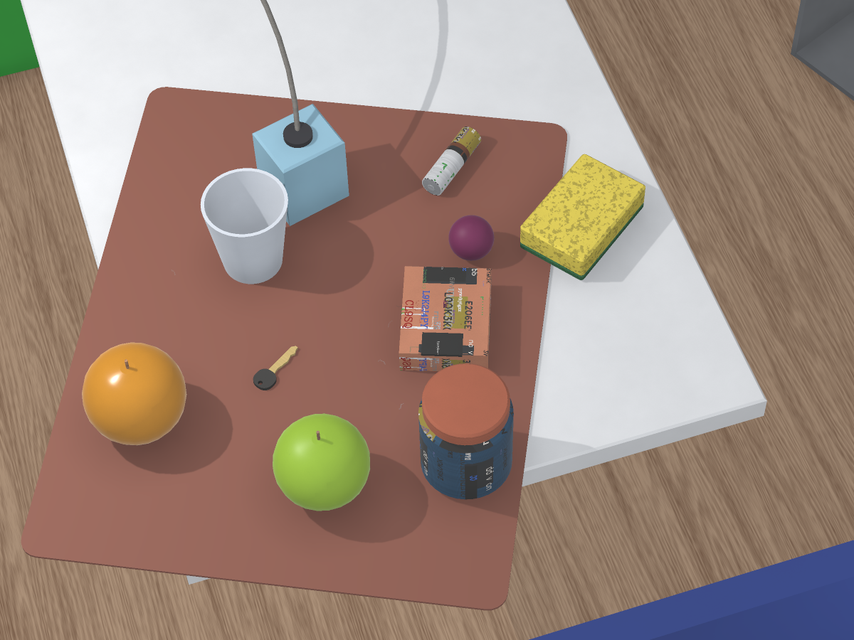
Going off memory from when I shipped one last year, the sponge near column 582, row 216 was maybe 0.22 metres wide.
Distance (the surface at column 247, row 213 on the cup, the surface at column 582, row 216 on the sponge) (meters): 0.29
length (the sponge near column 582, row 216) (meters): 0.11
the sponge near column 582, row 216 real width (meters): 0.07
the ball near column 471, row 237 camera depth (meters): 1.75
